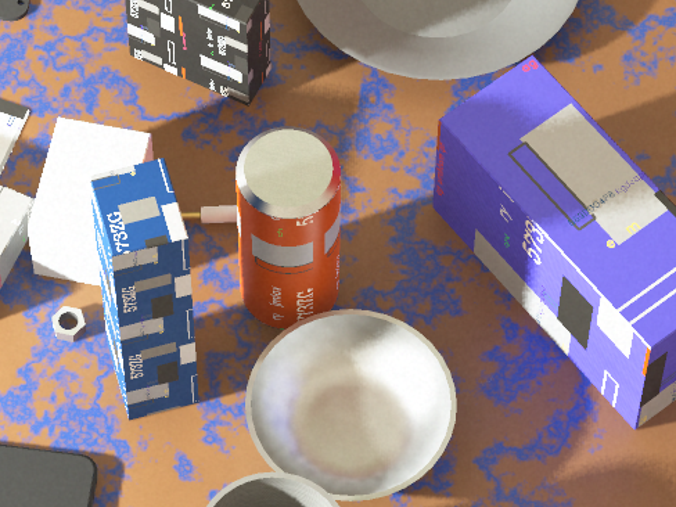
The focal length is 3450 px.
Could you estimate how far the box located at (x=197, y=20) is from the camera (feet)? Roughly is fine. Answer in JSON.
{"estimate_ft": 6}

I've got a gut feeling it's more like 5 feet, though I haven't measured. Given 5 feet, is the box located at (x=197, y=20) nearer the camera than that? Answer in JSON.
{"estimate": false}

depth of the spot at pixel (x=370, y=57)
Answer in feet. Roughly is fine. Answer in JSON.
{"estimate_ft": 6}

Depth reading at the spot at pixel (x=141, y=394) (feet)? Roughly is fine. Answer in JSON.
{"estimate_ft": 6}

